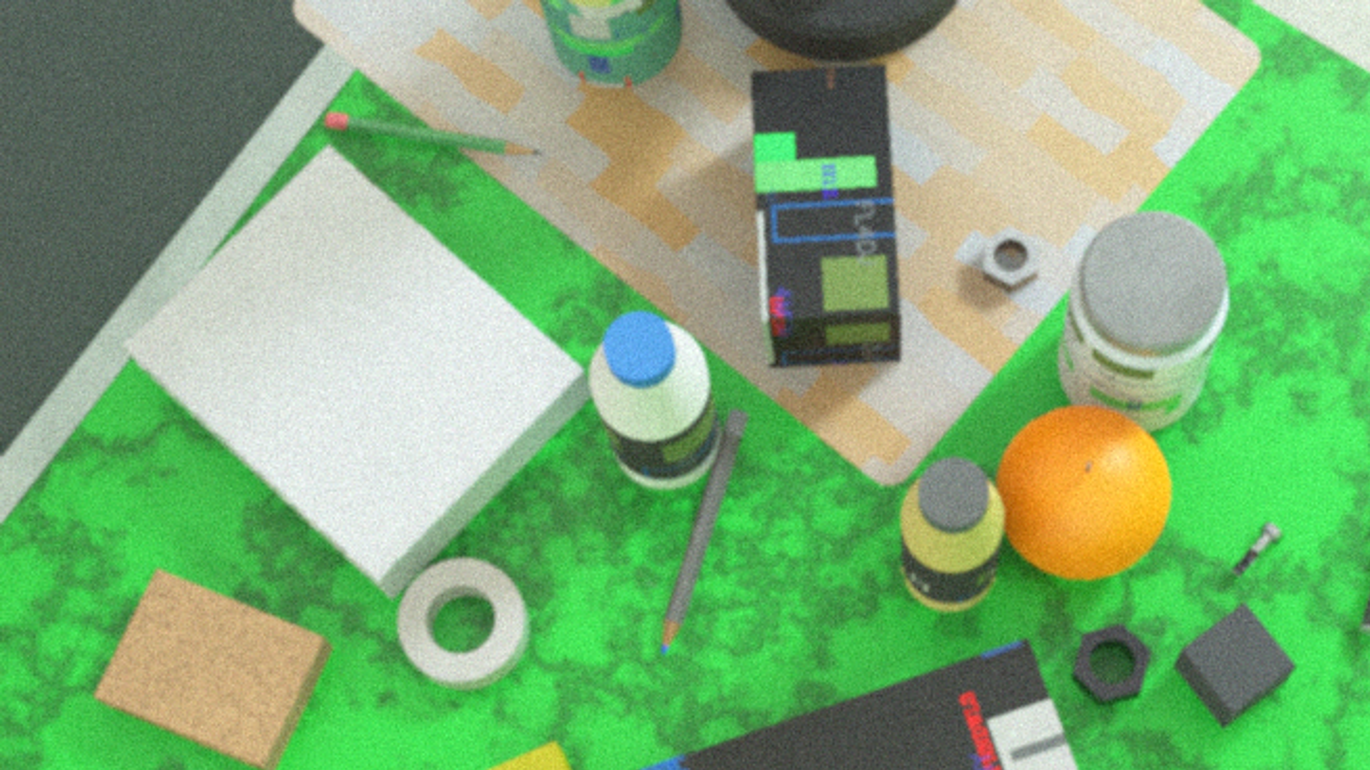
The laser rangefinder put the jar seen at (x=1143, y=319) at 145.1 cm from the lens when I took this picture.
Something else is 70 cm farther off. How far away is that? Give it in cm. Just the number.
215.1
